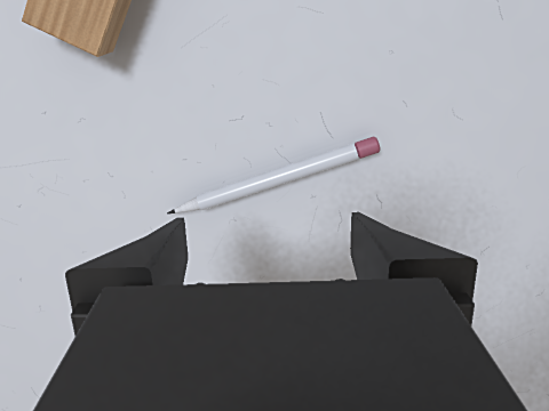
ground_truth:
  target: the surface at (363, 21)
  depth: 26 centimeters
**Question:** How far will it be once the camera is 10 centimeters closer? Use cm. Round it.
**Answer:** 16 centimeters

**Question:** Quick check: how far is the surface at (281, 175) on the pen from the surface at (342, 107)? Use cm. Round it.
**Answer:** Around 5 centimeters

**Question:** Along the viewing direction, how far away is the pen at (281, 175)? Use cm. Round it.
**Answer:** Around 29 centimeters

